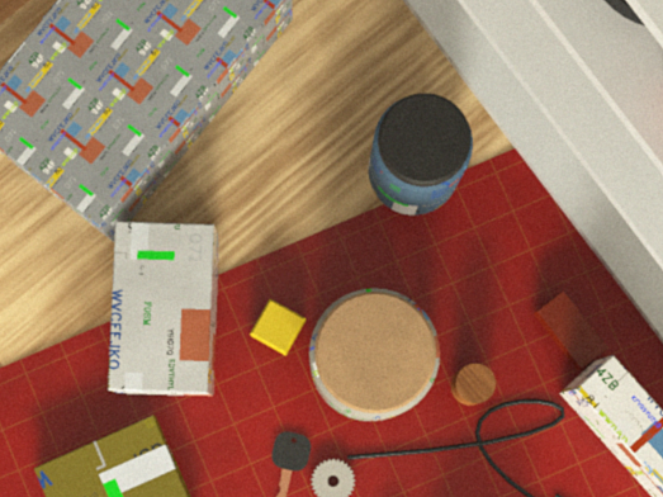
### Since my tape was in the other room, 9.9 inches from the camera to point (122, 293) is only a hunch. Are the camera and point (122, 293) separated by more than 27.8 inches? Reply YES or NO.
YES

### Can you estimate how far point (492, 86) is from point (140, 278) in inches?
11.9 inches

